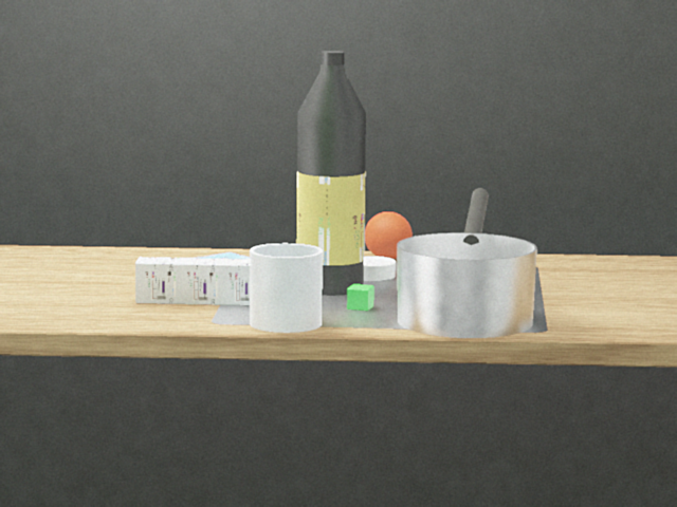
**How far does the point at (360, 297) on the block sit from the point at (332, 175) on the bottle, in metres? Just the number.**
0.17

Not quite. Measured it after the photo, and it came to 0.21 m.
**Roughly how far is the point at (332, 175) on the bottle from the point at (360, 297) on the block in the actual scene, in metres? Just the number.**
0.21

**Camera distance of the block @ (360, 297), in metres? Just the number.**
3.21

